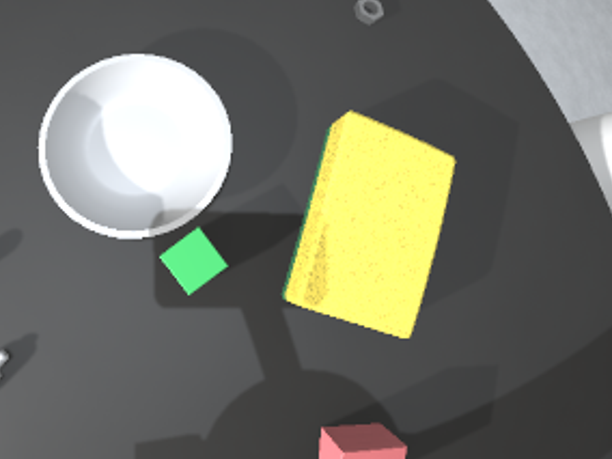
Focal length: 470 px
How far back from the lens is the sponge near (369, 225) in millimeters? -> 200 mm from the camera.
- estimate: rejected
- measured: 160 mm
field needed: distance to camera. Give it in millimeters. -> It's 160 mm, as stated.
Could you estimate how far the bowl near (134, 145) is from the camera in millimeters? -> The depth is 160 mm.
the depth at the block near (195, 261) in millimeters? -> 150 mm.
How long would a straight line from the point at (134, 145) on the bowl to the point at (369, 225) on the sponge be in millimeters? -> It comes to 86 mm.
